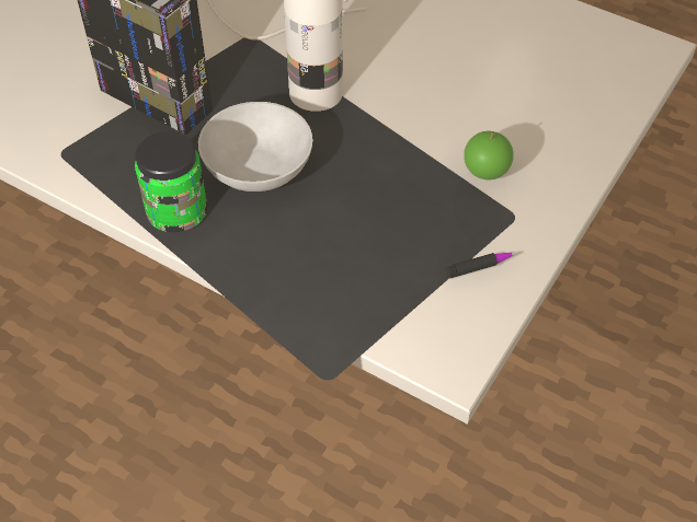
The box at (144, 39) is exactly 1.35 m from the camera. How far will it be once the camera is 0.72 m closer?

That comes to 0.63 m.

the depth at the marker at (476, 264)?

The depth at the marker at (476, 264) is 1.29 m.

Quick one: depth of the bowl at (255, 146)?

The camera sees the bowl at (255, 146) at a depth of 1.43 m.

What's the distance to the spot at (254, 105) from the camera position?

Relative to the camera, the spot at (254, 105) sits at a depth of 1.42 m.

